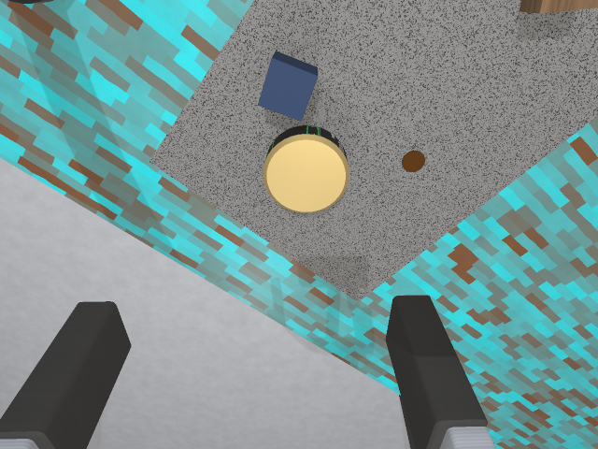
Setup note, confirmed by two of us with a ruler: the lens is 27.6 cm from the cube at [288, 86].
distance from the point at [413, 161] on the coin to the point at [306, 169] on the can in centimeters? around 10.3 cm
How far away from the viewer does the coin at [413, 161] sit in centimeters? around 34.1 cm
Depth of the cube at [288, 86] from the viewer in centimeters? 27.6 cm
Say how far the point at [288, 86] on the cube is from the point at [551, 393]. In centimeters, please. around 56.1 cm
